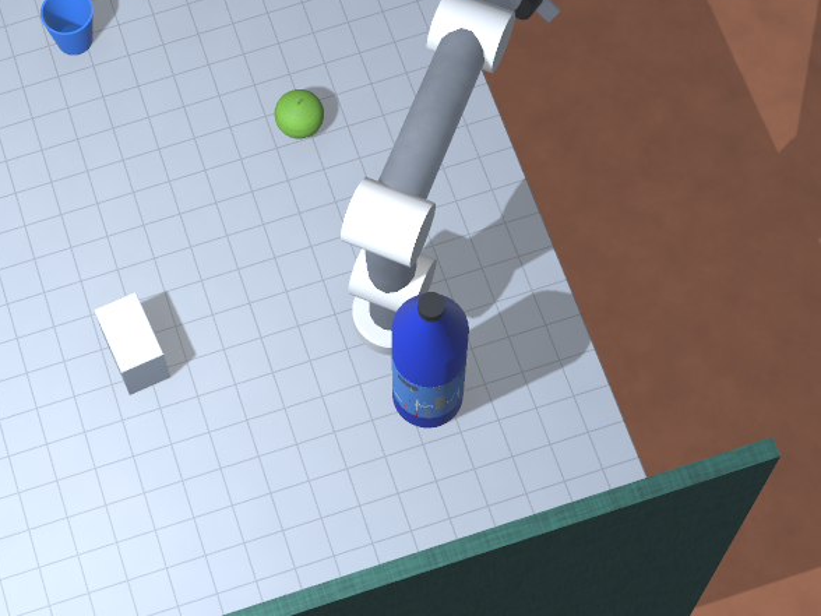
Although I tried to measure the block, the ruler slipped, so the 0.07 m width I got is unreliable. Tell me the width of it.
About 0.06 m across.

